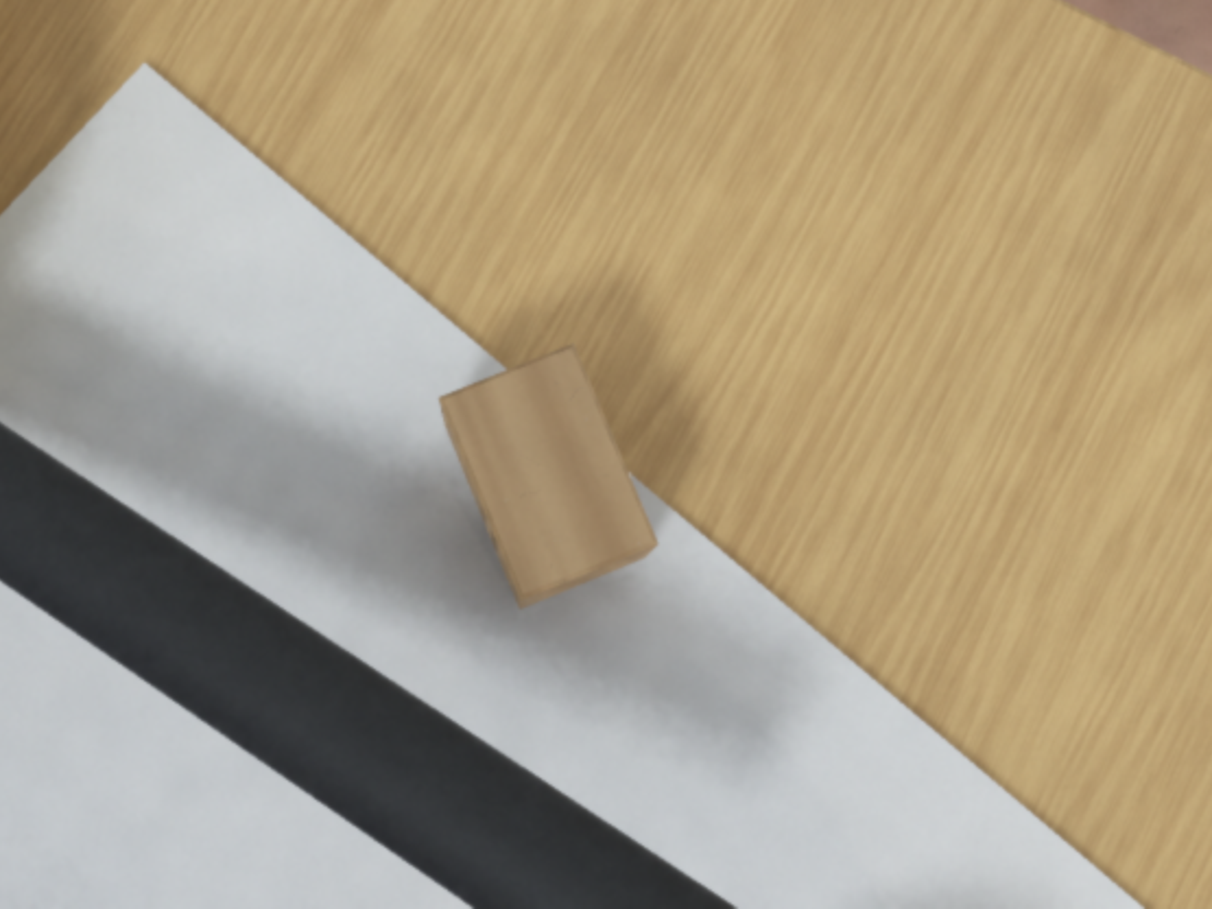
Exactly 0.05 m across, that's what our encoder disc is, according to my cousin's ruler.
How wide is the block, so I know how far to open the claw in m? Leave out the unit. 0.026
